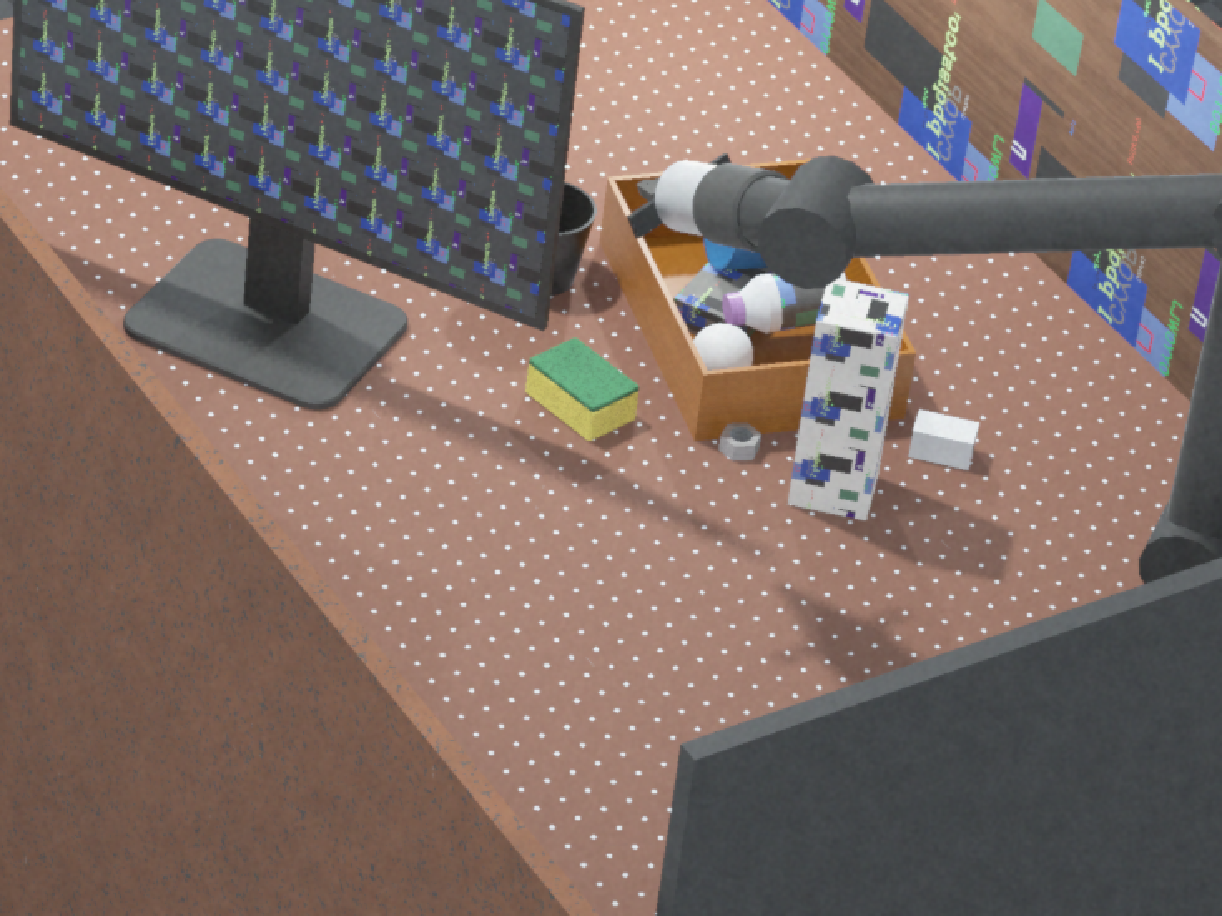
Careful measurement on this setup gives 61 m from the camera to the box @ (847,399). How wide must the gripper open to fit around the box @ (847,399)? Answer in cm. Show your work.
61 m can't be right, so I'll go by the picture.
Depth ≈ 426.9 cm
Opposite edges: (806, 392), (888, 406)
Span in the image = √((888 − 806)² + (406 − 392)²) = 83 px
Focal length ≈ 4950 px
True span = depth × span in the image / focal length = 426.9 × 83 / 4950 = 7.2 cm
